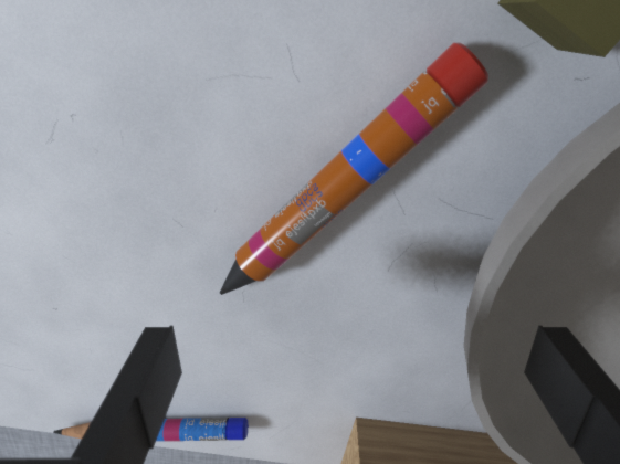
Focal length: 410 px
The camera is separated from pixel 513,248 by 3.7 in.
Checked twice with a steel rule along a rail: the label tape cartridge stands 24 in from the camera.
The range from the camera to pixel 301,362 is 6.8 in.
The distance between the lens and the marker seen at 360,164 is 4.6 in.
